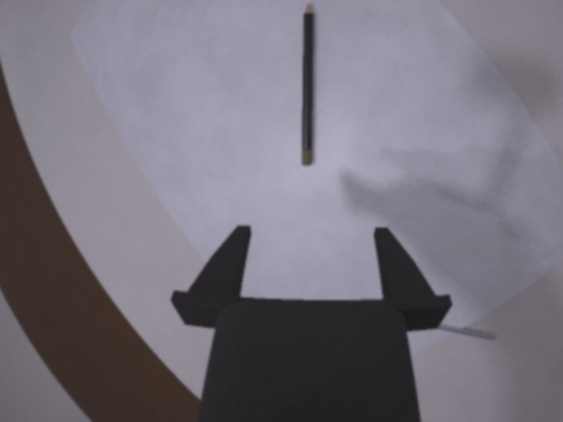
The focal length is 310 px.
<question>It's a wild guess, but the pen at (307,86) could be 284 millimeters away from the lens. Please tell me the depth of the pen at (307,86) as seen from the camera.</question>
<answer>227 millimeters</answer>
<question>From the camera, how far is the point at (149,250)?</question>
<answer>359 millimeters</answer>
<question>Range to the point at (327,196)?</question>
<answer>255 millimeters</answer>
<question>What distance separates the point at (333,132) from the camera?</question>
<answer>238 millimeters</answer>
